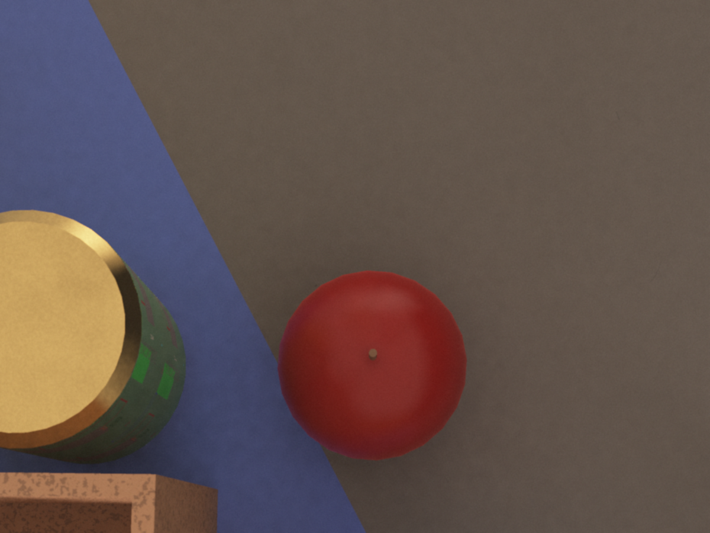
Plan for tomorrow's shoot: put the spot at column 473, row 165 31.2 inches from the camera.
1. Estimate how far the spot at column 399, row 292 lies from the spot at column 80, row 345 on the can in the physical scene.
4.6 inches.
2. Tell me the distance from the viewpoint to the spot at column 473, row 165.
22.4 inches.
